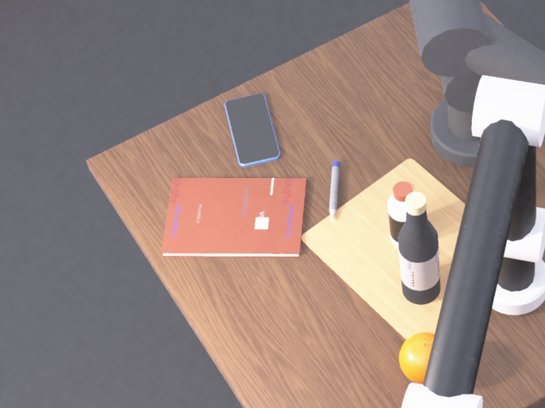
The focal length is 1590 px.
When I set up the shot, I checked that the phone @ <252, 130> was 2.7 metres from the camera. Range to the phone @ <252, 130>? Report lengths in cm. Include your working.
Depth ≈ 270.0 cm, as given
So the depth is 270.0 cm.
